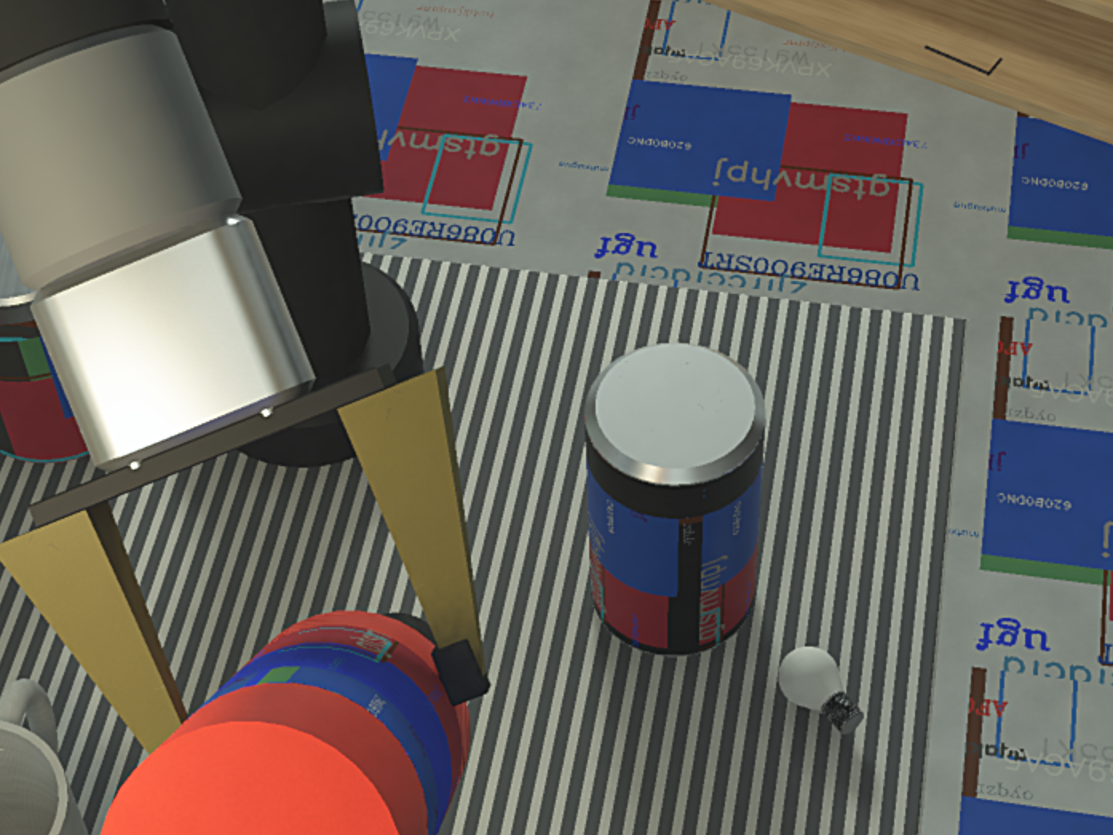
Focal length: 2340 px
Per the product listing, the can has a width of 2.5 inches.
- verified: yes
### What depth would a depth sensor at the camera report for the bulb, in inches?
35.3

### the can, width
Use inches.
2.5

